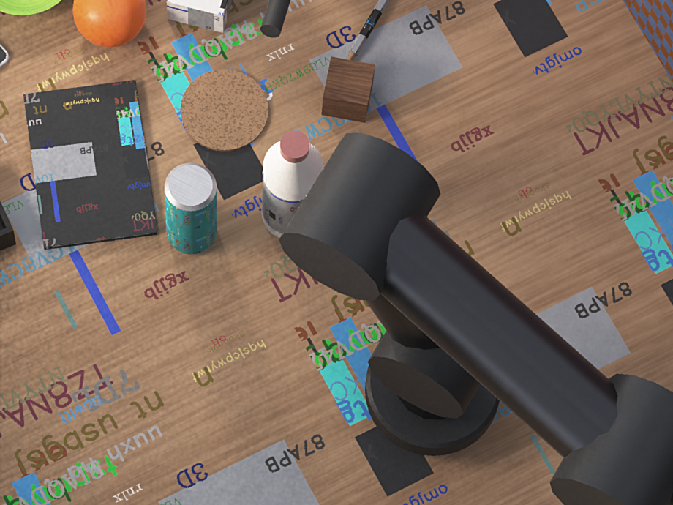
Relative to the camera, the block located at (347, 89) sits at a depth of 3.11 m.
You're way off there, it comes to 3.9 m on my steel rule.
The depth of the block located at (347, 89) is 3.9 m.
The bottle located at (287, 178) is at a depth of 3.72 m.
